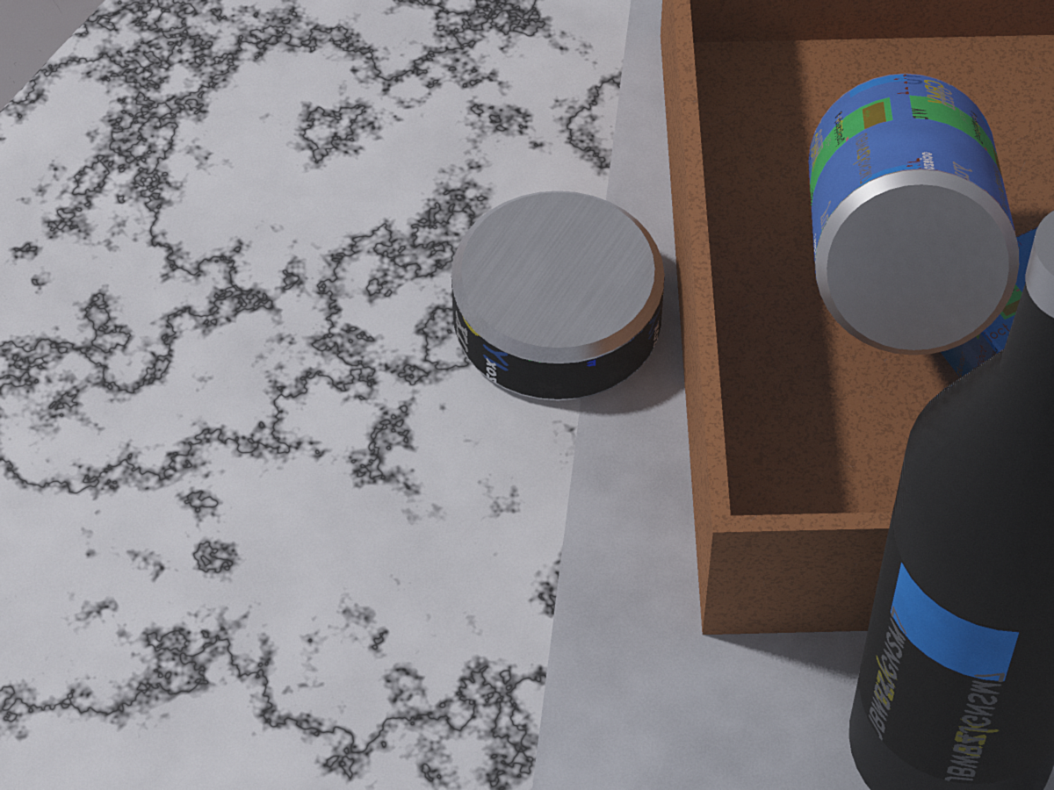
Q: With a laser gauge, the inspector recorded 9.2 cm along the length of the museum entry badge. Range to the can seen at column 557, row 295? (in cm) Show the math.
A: Physical size ≈ 8.3 cm
Edges: (452, 295), (662, 295)
Apparent size = 662 - 452 = 210 px
Focal length ≈ 2730 px
Distance = focal length × physical size / apparent size = 2730 × 8.3 / 210 = 107.9 cm
